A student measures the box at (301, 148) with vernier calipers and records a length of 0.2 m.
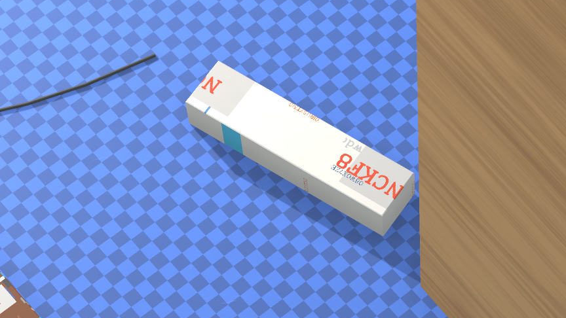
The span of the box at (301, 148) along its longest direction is 0.2 m.
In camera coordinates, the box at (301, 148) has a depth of 2.1 m.
